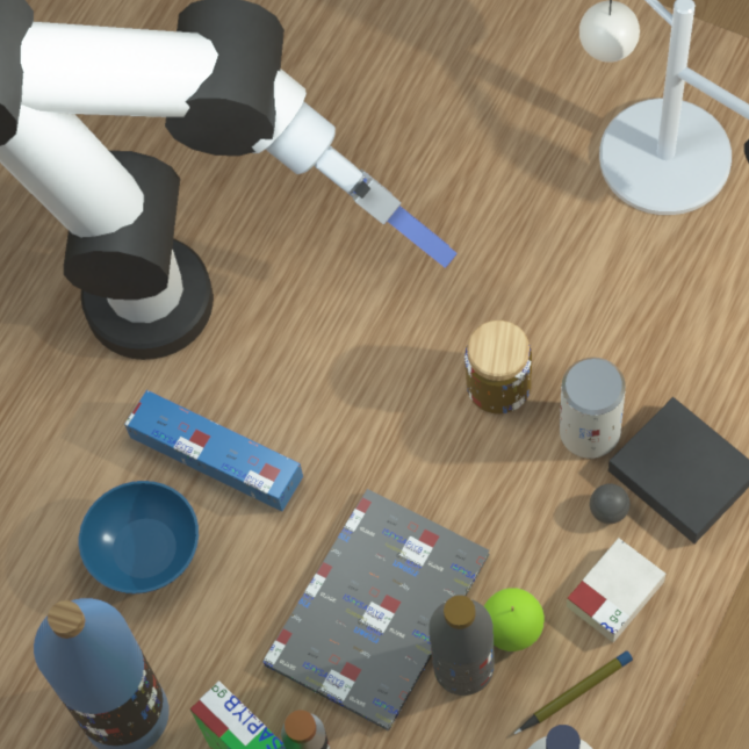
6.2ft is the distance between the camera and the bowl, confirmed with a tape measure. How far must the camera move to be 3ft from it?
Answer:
3.2ft
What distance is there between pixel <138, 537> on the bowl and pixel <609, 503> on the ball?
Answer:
1.4ft
